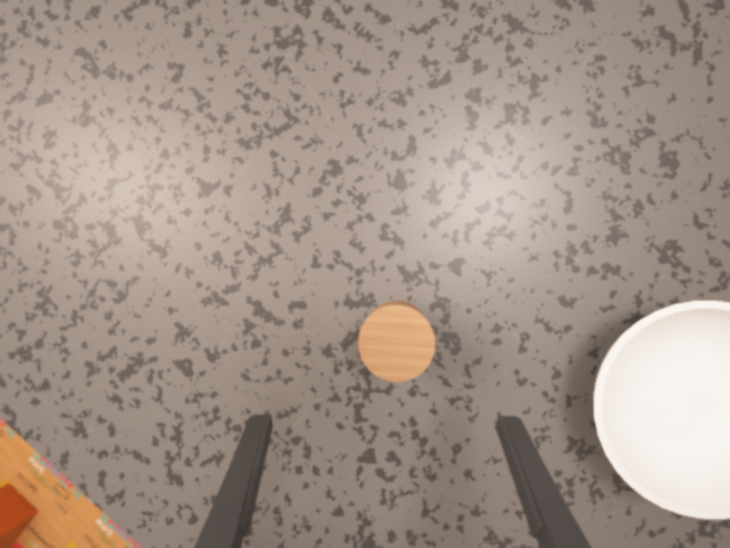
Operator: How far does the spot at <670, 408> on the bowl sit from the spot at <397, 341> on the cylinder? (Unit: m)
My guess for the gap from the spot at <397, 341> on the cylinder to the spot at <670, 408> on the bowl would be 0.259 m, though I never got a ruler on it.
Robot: Straight line: 0.134 m.
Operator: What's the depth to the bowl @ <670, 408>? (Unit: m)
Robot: Approximately 0.182 m.
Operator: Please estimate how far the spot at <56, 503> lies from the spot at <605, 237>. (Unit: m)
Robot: That's roughly 1.473 m.
